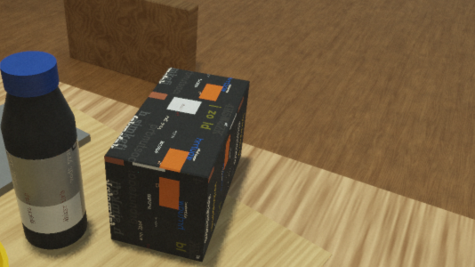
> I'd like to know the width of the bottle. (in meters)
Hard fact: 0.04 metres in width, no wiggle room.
0.04 metres
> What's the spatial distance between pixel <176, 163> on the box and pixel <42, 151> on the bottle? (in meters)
0.076 metres
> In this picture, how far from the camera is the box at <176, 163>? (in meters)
0.287 metres
